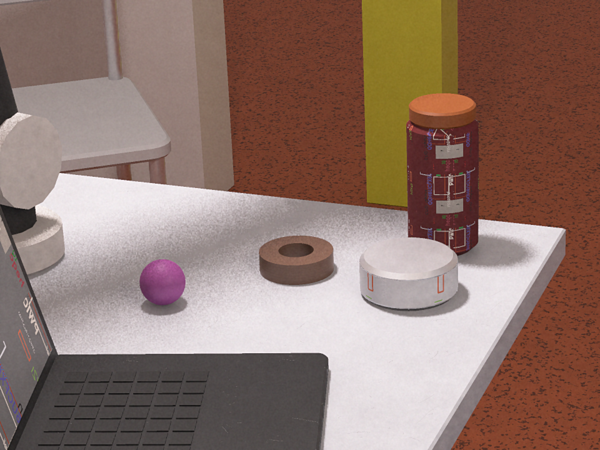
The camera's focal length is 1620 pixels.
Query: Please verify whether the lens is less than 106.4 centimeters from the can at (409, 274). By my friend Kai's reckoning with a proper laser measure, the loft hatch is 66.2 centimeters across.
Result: no
